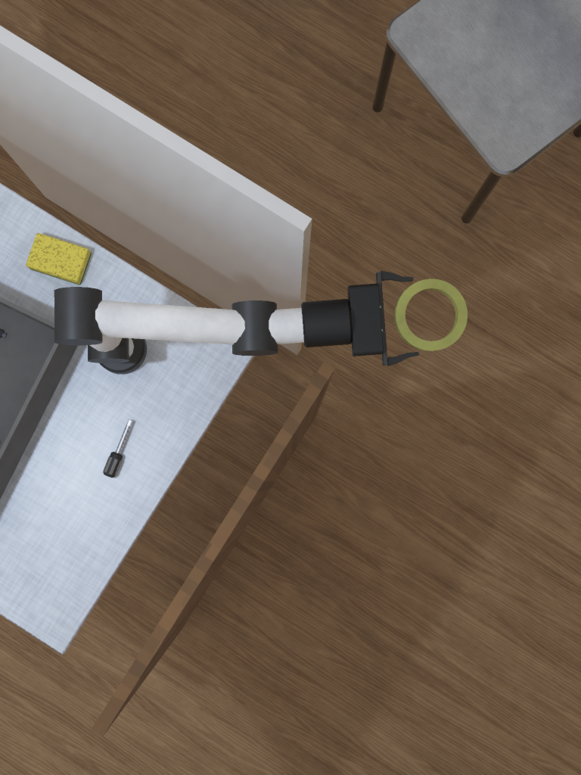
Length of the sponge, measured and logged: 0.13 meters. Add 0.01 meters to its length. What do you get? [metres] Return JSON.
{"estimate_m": 0.14}
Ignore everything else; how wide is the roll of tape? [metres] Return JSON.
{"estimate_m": 0.13}
